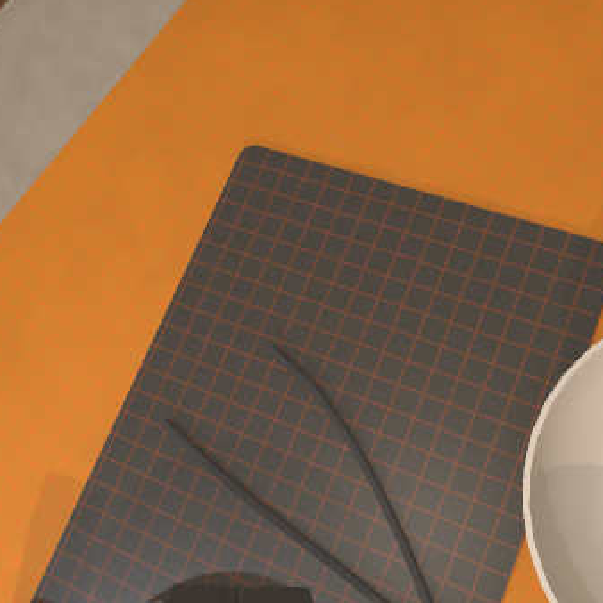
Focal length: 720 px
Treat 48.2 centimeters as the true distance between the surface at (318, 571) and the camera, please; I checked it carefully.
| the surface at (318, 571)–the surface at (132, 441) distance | 16.9 centimeters |
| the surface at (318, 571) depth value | 48.2 centimeters |
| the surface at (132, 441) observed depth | 53.8 centimeters |
